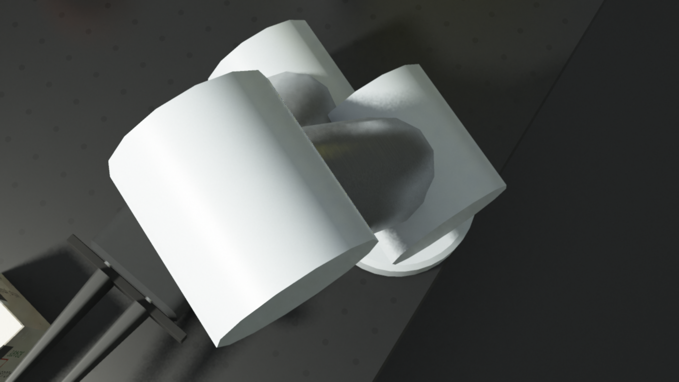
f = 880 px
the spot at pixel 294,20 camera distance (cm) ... 59.6
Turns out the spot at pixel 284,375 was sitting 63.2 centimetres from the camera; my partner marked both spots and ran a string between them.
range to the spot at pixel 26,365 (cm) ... 52.9
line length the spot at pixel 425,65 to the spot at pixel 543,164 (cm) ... 78.4
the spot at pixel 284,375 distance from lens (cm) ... 63.2
